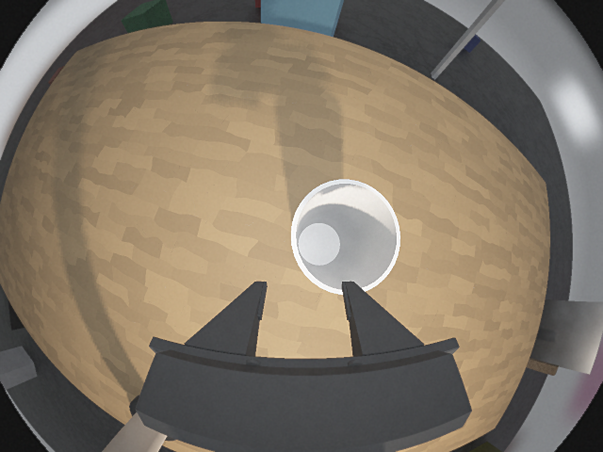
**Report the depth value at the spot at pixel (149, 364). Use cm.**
19.1

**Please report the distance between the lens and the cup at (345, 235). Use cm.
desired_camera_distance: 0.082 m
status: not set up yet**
22.3

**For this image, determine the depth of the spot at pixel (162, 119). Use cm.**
24

